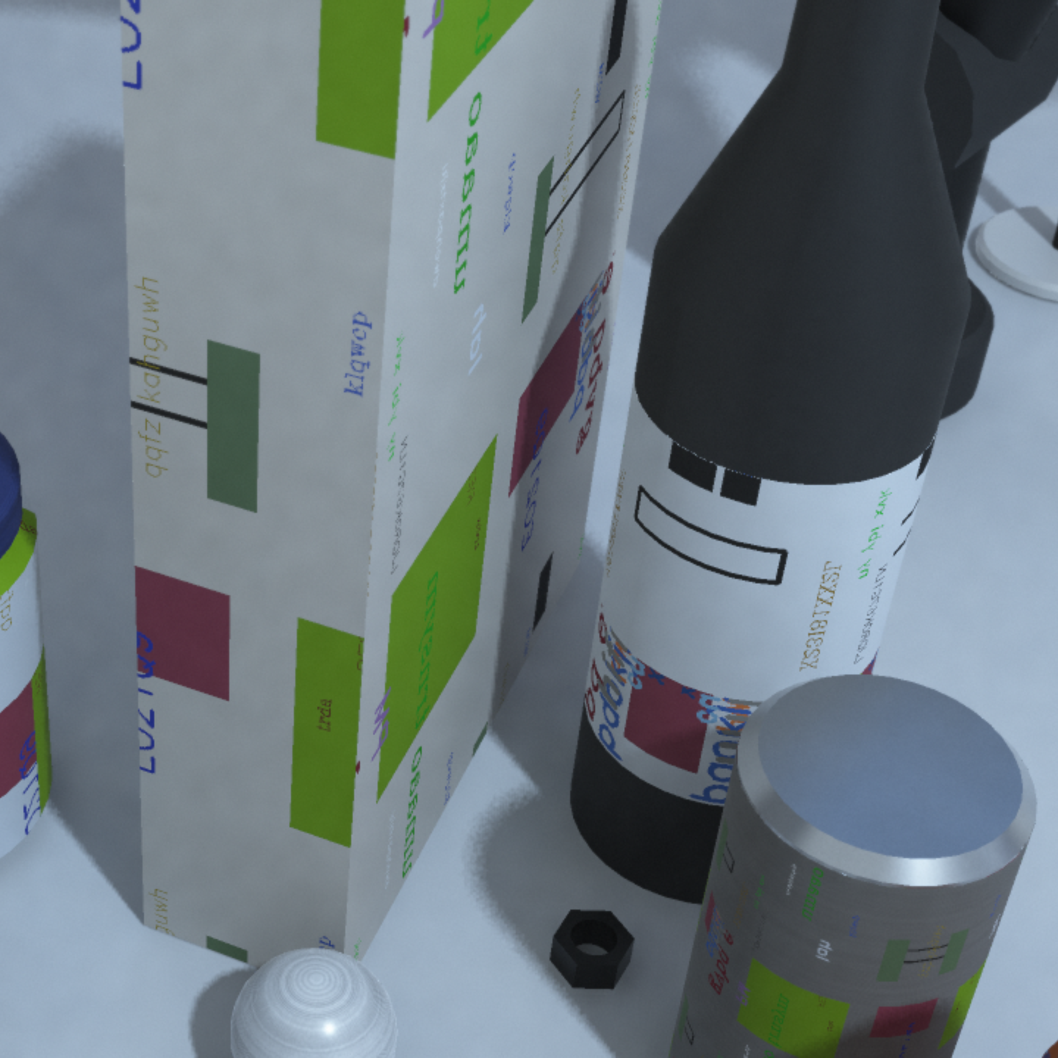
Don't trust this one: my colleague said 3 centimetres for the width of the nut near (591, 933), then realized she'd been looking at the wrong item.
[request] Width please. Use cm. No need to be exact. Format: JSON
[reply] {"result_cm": 2}
